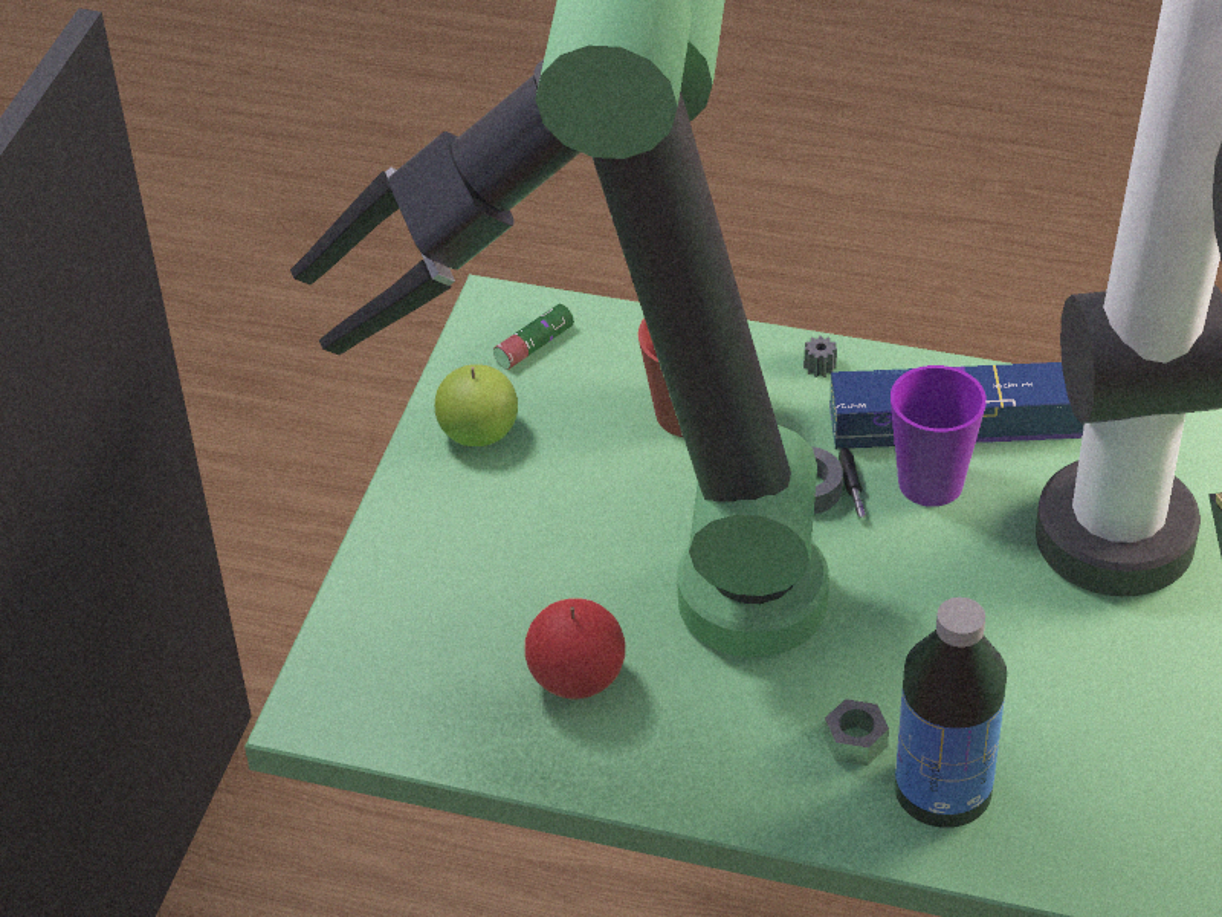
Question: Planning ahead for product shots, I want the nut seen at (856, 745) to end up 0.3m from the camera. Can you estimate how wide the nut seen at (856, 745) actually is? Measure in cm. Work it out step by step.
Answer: Depth ≈ 170.1 cm
Edge pixels: (825, 727), (888, 737)
Apparent size = √((888 - 825)² + (737 - 727)²) = 64 px
Focal length ≈ 2510 px
Real size = depth · apparent size / focal length = 170.1 · 64 / 2510 = 4.3 cm
